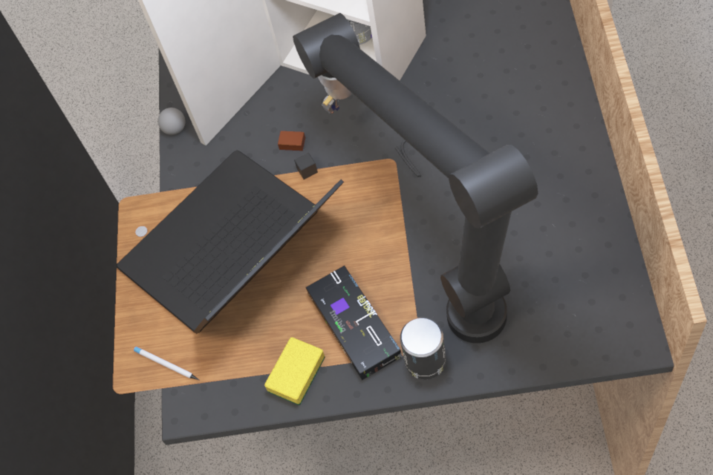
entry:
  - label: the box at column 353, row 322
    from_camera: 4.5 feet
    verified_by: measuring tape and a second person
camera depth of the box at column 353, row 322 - 4.5 feet
